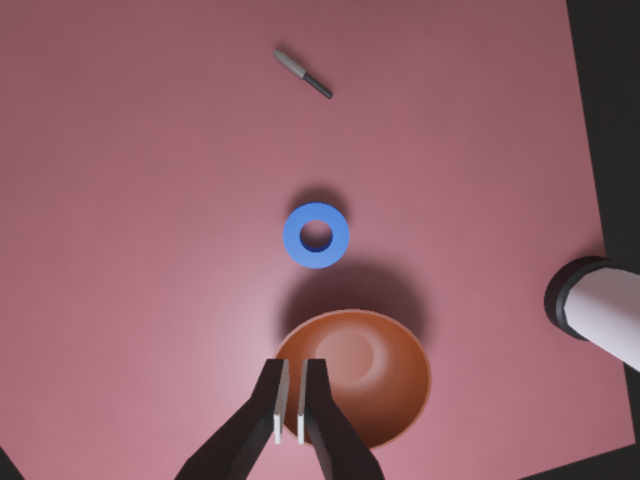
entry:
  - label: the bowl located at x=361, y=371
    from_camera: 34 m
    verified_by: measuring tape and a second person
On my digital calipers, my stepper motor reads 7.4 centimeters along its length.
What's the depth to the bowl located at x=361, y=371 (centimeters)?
34 m can't be right. It looks like about 33.9 centimeters.
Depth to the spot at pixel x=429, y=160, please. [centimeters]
29.4 centimeters
